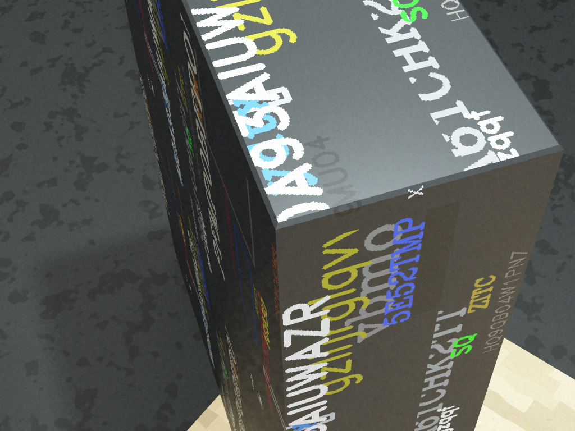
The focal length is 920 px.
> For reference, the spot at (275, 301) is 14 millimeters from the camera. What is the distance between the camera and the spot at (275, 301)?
It looks closer to 180 millimeters, so I'd double-check that 14 millimeters.
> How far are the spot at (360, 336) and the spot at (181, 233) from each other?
214 millimeters.
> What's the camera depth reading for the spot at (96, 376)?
449 millimeters.
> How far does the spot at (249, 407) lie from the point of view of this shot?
302 millimeters.
